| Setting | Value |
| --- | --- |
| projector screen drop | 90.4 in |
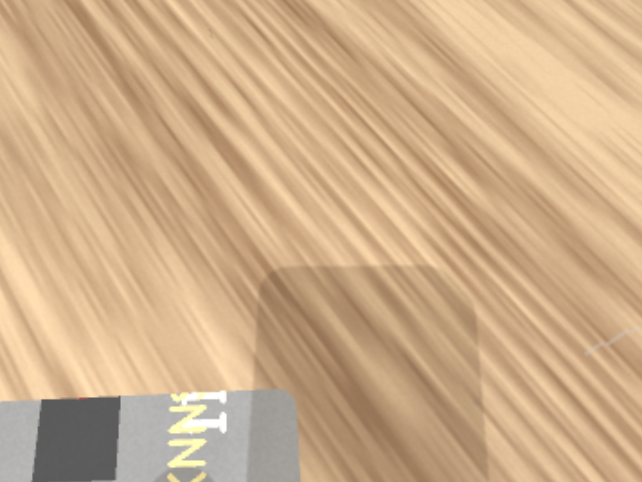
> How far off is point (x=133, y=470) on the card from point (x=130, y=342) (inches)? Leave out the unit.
0.9
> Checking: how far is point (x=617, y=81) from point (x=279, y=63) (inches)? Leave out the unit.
2.8
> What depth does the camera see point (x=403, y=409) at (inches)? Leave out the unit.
5.4
